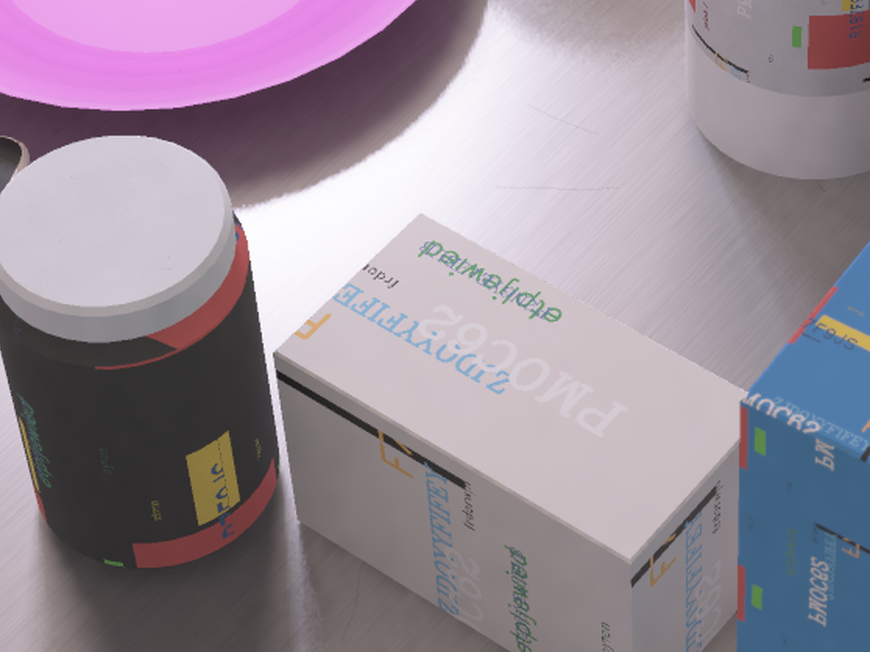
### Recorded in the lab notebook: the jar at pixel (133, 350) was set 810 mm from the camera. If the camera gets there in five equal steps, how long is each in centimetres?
16.2

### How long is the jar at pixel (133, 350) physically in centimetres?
12

